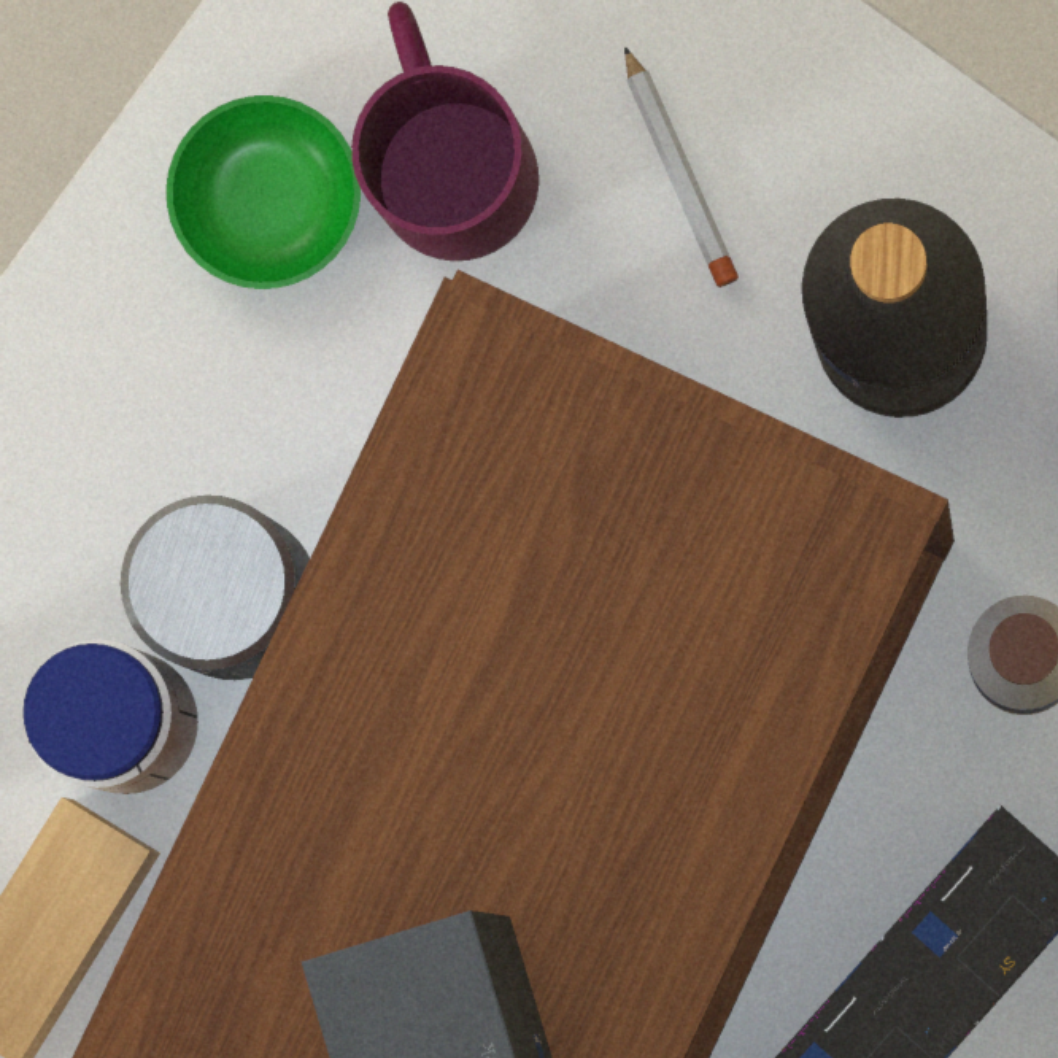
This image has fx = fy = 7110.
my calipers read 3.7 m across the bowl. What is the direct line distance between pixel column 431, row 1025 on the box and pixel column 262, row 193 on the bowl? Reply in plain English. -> Roughly 0.6 m in a straight line.
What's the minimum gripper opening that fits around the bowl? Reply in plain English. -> Roughly 0.08 m. The 3.7 m figure must have the wrong number or unit.
